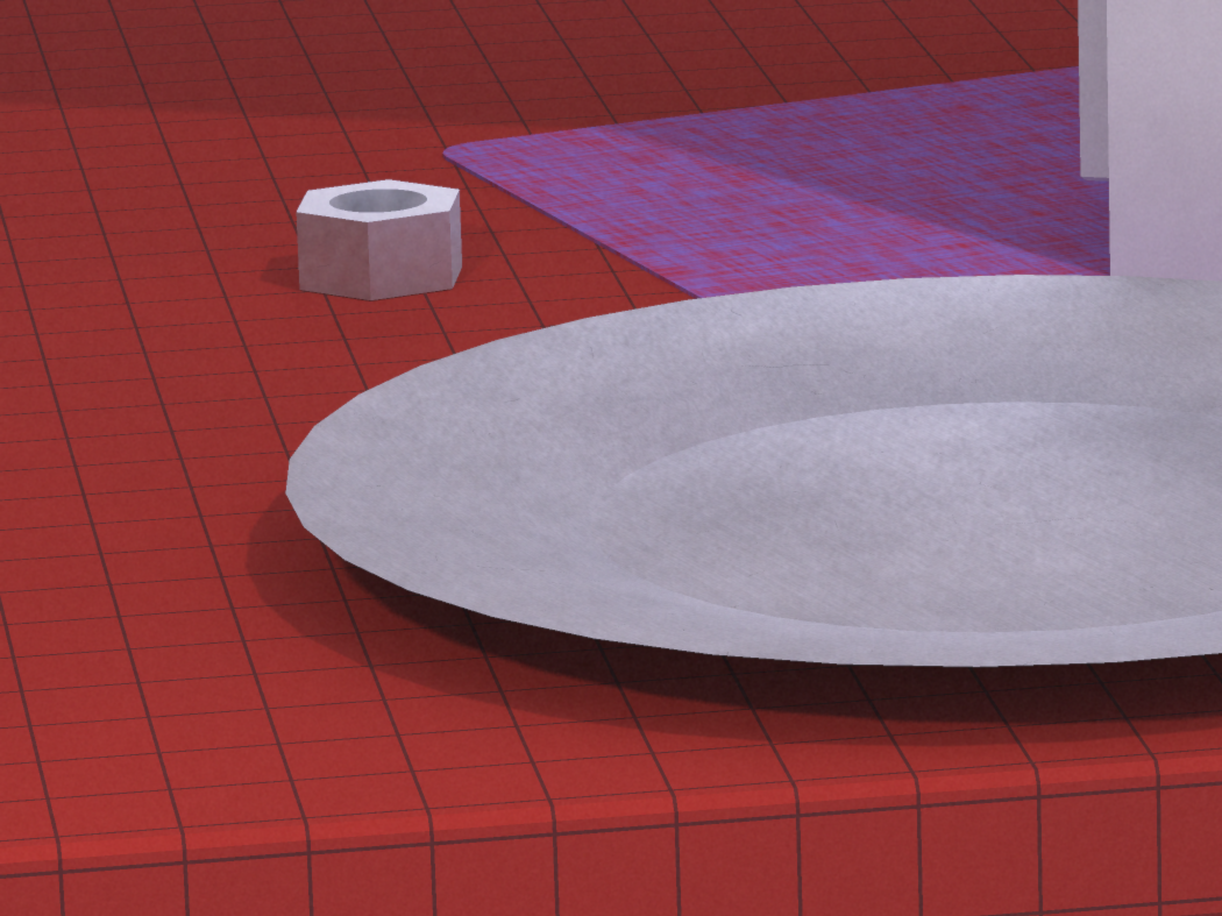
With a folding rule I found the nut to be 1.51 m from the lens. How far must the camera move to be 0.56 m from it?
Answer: 0.95 m
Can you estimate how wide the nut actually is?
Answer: Approximately 0.03 m
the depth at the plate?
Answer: Approximately 1.37 m
